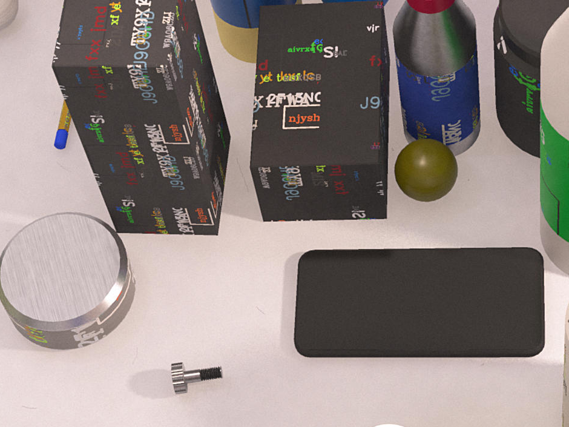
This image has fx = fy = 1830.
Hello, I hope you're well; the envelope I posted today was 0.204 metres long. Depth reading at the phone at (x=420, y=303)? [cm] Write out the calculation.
Actual span ≈ 15.1 cm
Edges: (296, 302), (544, 302)
Apparent span = 544 - 296 = 248 px
Depth = focal length × actual span / apparent span = 1830 × 15.1 / 248 = 111.4 cm
